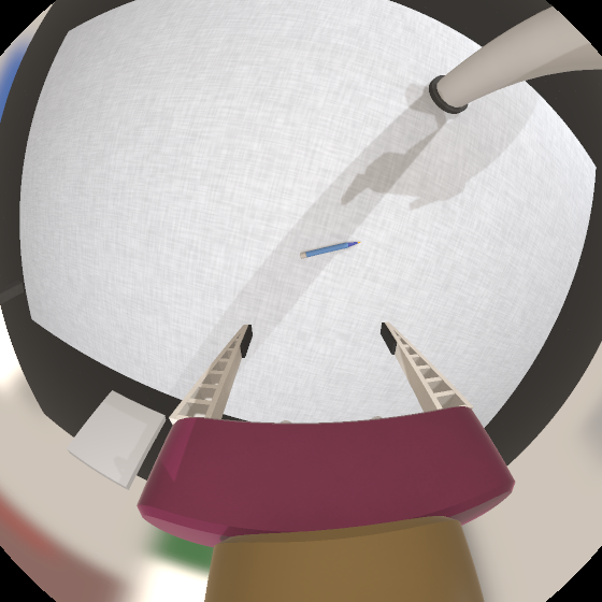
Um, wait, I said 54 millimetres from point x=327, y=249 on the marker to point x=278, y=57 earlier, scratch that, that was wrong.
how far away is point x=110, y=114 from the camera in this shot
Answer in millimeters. About 325 millimetres from the camera.
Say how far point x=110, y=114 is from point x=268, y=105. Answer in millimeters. About 411 millimetres.
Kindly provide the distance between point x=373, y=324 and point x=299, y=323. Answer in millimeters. It's about 161 millimetres.
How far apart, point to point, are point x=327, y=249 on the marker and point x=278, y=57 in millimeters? roughly 417 millimetres
